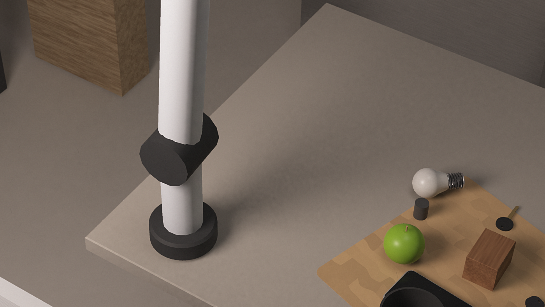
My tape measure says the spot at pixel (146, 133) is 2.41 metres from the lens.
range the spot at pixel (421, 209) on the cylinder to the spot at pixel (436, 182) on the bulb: 0.04 metres
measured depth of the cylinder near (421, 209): 1.37 metres
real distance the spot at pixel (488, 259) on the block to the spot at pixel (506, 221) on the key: 0.11 metres
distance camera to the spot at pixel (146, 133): 2.41 metres
